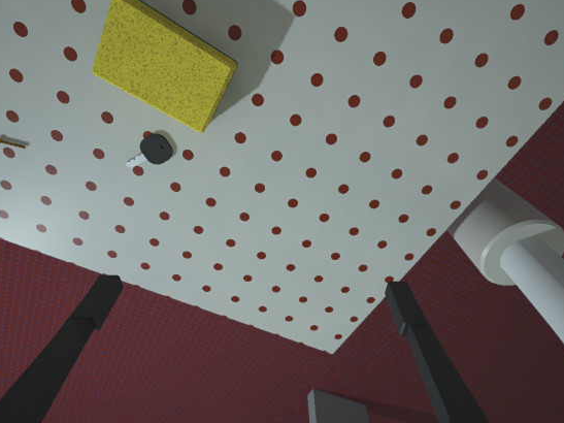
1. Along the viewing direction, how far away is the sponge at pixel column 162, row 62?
Roughly 258 mm.
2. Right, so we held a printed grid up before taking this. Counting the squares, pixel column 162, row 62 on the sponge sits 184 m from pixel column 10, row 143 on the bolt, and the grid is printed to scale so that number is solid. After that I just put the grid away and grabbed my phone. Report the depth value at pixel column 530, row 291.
317 mm, roughly.
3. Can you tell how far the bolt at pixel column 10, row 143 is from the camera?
Roughly 319 mm.
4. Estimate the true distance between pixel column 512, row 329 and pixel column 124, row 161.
approx 1660 mm
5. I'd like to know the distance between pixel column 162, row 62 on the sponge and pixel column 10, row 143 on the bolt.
184 m can't be right. It looks like about 184 mm.
